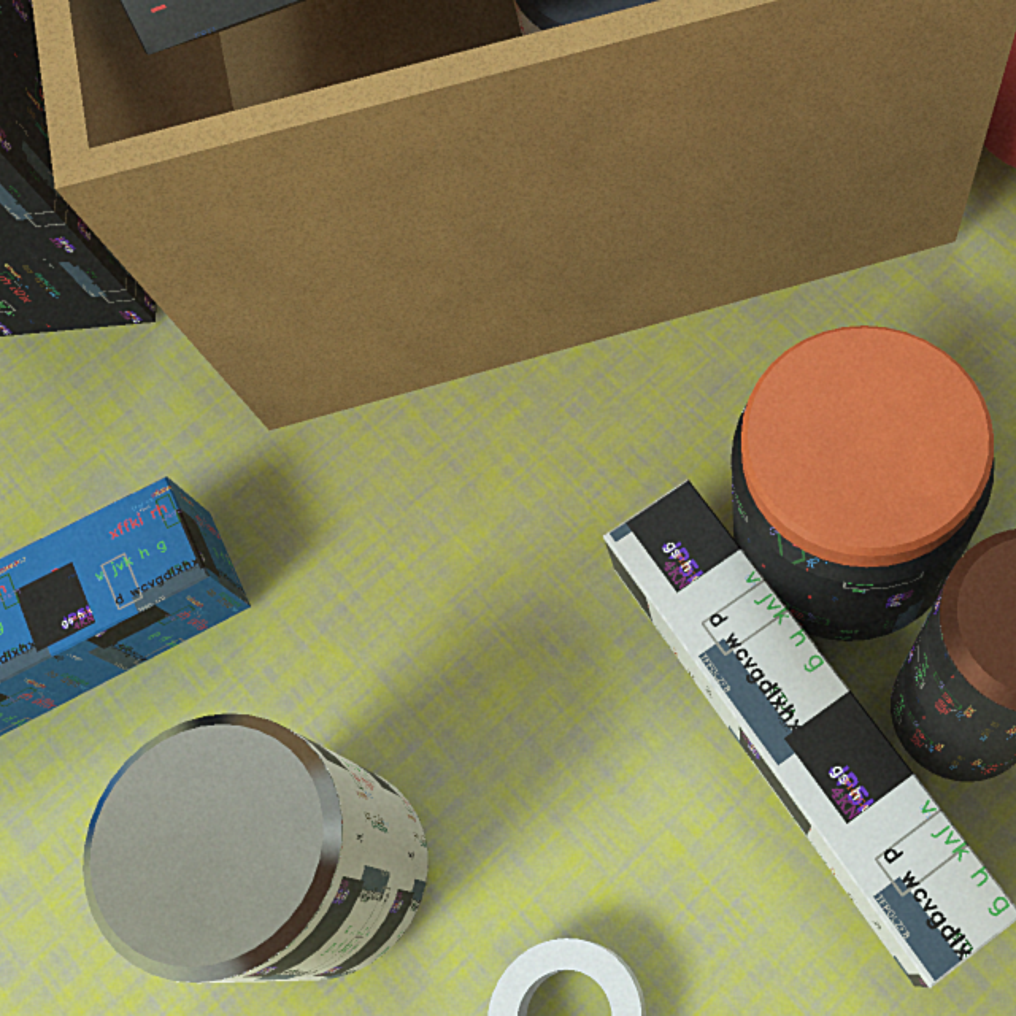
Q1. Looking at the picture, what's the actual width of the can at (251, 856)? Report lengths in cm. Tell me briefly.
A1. Somewhere near 7.2 centimeters.

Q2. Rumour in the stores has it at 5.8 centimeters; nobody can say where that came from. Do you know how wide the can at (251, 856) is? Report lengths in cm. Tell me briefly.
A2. Roughly 7.2 centimeters.

